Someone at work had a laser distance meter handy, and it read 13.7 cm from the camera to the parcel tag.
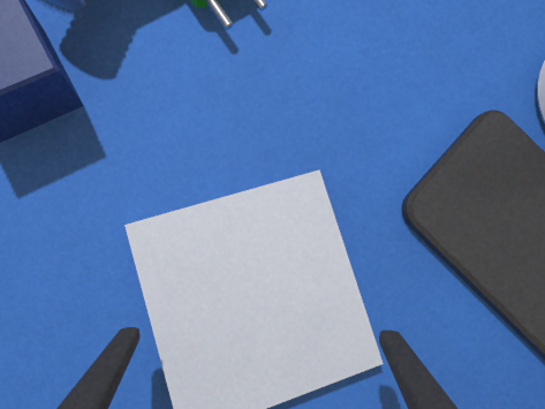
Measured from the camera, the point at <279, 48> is 20.7 cm away.
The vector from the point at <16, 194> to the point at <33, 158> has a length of 1.6 cm.
